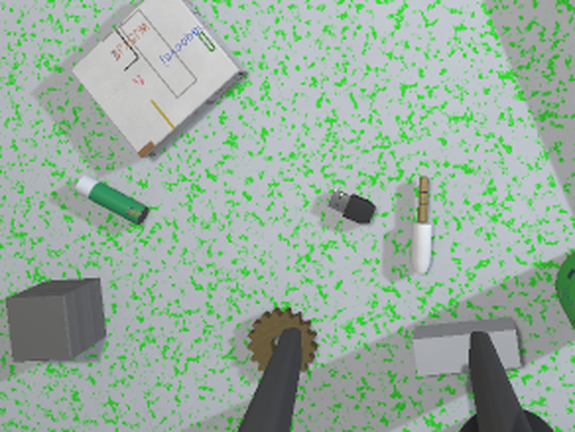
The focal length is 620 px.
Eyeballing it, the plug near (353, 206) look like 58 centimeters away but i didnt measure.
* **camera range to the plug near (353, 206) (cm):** 40.3
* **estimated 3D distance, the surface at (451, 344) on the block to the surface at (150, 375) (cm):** 21.9
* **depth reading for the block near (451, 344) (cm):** 38.9
